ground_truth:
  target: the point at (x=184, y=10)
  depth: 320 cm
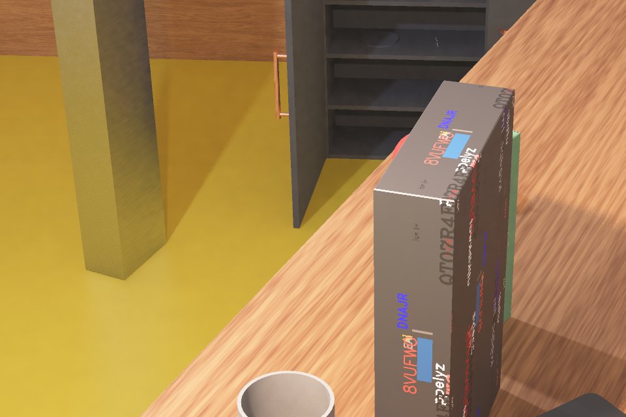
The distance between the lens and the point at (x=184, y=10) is 320 cm.
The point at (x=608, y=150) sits 131.7 cm from the camera.
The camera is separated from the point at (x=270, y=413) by 90.8 cm.
